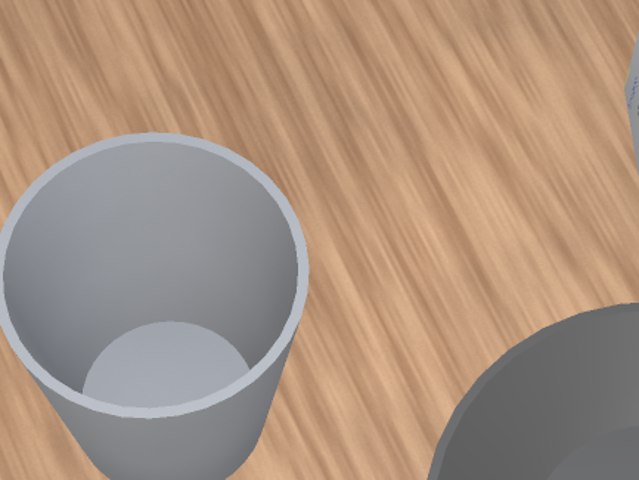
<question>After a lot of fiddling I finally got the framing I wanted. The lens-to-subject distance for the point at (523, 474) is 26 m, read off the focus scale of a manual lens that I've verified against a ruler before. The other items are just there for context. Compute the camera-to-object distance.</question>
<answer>It looks closer to 26.3 inches, so I'd double-check that 26 m.</answer>
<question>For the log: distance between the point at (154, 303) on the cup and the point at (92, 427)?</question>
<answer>3.5 inches.</answer>
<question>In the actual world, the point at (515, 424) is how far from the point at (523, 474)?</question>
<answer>0.6 inches.</answer>
